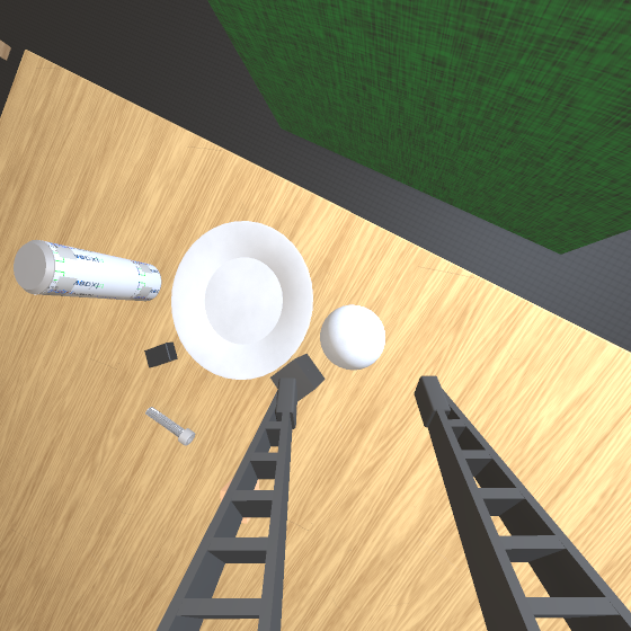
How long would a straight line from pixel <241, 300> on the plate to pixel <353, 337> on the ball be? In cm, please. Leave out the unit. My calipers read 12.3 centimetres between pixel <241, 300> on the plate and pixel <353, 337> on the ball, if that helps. 12.3
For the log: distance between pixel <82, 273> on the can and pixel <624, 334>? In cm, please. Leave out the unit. 94.5
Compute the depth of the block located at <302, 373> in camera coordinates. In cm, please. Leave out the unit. 20.8
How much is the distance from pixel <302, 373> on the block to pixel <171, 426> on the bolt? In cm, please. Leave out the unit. 15.8
